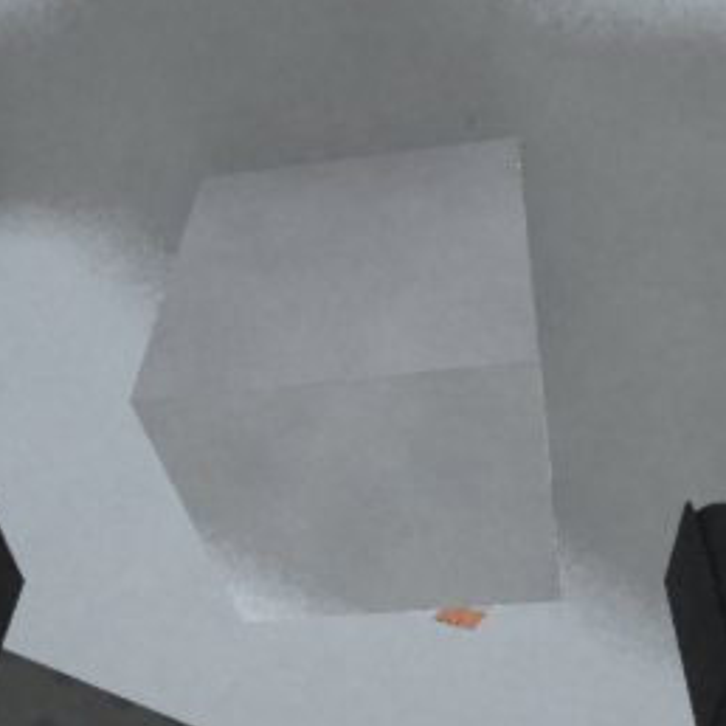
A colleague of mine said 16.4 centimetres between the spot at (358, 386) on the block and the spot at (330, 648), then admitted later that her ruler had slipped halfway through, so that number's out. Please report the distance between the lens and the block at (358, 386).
roughly 14.3 centimetres
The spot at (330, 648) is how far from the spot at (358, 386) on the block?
roughly 18.5 centimetres
